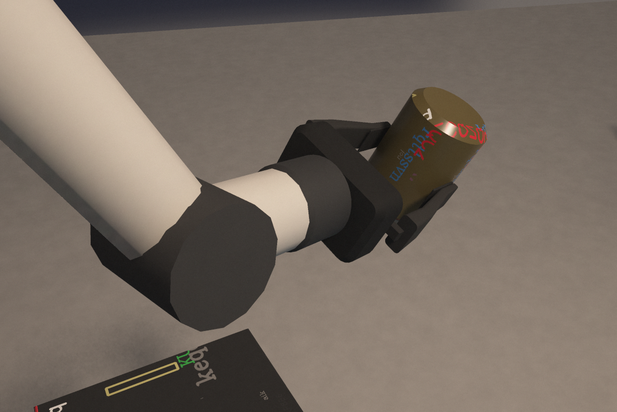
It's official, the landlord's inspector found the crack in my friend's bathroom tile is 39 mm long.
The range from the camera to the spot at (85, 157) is 230 mm.
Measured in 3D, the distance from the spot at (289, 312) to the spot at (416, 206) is 1064 mm.
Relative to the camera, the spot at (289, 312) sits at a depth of 1484 mm.
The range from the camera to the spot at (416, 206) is 461 mm.
